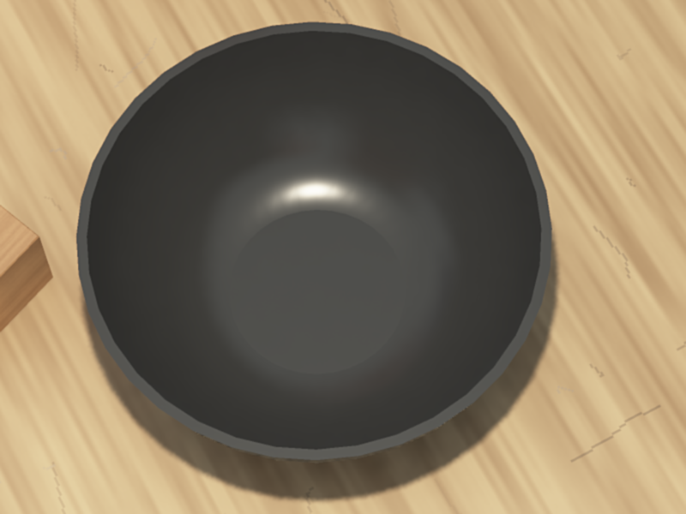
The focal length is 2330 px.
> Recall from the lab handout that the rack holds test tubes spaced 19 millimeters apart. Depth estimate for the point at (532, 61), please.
Approx. 733 millimeters
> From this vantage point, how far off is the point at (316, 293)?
Approx. 700 millimeters
